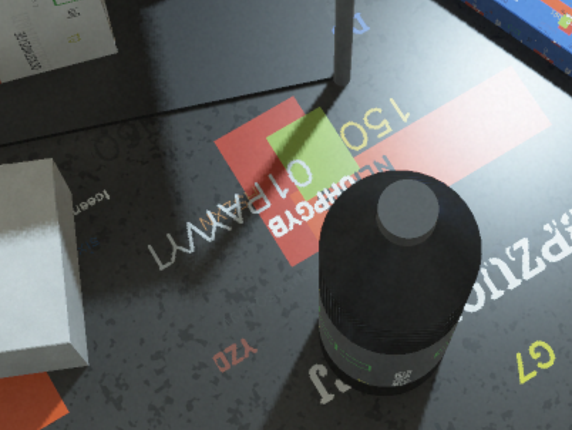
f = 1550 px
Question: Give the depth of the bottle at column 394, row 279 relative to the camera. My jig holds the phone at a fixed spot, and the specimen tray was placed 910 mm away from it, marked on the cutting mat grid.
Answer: 793 mm

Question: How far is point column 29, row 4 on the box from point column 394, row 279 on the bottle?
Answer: 343 mm

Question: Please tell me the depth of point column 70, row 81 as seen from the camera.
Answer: 1102 mm

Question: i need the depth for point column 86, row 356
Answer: 1046 mm

